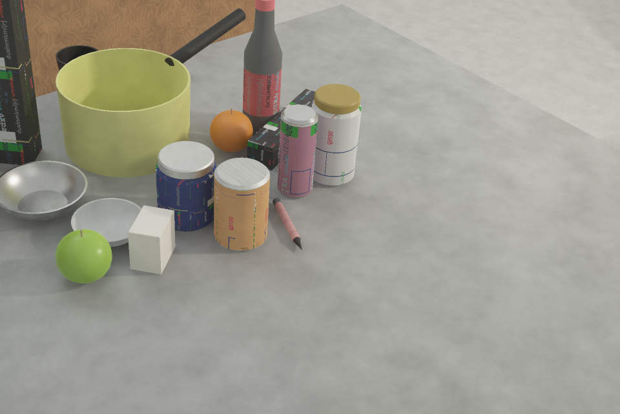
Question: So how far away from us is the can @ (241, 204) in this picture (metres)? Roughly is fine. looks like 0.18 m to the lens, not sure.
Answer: 1.2 m.

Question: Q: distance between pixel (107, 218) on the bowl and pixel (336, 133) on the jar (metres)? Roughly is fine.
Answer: 0.35 m.

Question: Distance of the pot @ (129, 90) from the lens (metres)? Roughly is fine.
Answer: 1.5 m.

